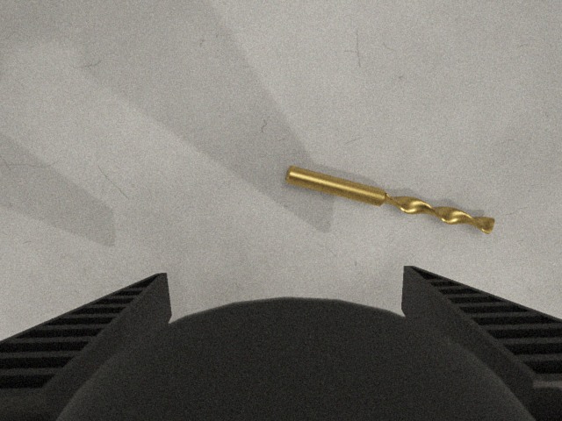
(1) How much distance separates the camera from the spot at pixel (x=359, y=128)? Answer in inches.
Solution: 5.5
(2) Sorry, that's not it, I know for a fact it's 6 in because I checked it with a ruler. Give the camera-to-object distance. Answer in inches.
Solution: 6
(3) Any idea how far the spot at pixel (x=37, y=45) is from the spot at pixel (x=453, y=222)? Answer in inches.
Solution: 7.3
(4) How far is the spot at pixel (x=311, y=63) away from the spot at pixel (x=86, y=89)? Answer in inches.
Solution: 3.5
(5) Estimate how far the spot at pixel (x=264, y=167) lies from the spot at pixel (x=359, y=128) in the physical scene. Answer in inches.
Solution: 1.7
